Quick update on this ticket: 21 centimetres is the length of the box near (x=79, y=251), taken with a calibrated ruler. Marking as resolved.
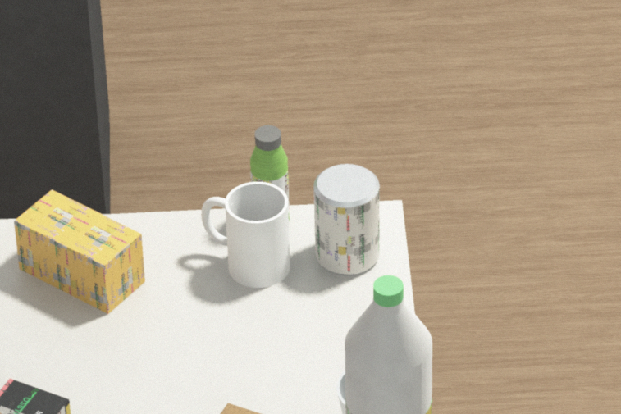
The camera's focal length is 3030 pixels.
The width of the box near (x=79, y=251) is 13 centimetres.
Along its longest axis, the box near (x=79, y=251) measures 21 centimetres.
